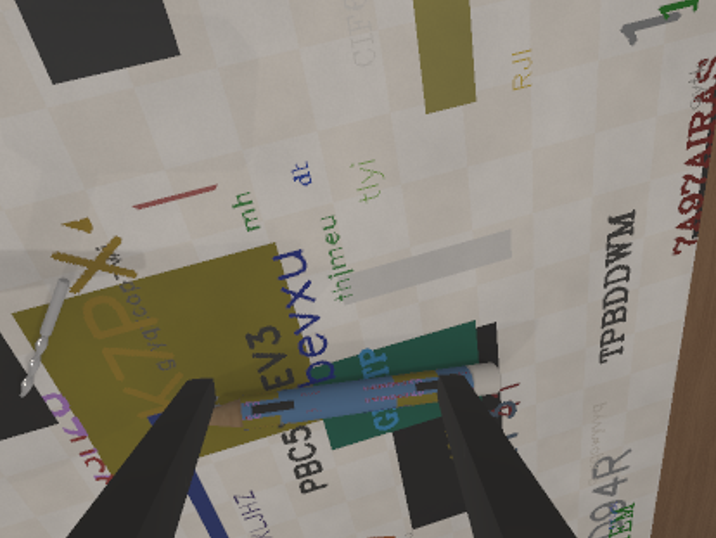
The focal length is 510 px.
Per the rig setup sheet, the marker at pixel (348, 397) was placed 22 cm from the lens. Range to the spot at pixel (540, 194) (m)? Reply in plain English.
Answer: 0.213m from the camera.
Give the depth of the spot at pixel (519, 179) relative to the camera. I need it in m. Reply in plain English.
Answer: It's 0.208m away.
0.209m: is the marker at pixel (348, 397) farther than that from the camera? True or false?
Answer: true
